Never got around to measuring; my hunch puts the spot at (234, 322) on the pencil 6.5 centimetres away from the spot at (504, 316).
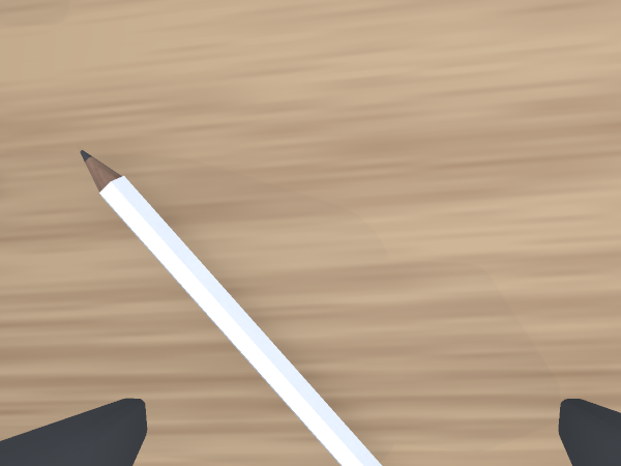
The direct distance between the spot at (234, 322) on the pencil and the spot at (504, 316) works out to 5.7 centimetres.
